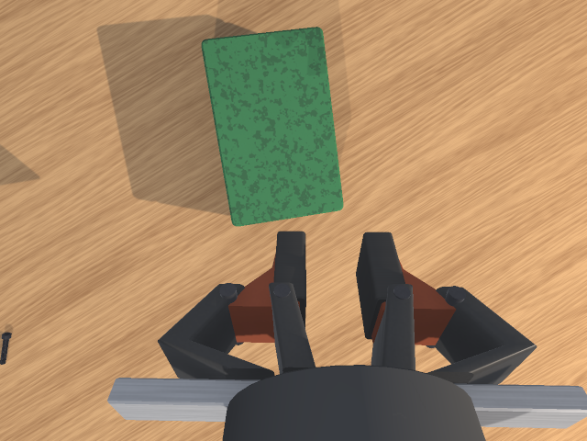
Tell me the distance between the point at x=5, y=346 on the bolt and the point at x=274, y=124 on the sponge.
214mm.
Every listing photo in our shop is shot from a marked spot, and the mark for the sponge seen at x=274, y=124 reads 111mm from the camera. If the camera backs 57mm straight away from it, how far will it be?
168mm.
